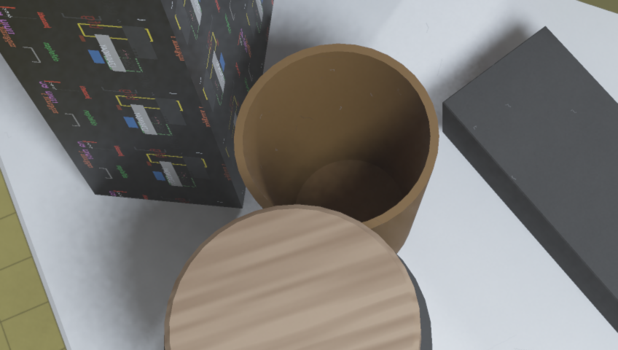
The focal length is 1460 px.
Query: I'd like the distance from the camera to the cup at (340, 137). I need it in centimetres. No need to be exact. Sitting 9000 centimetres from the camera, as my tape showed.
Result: I think there's been a mix-up: it looks like 57 centimetres, not 9000 centimetres.
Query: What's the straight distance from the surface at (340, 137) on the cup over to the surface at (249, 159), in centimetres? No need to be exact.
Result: 7 centimetres
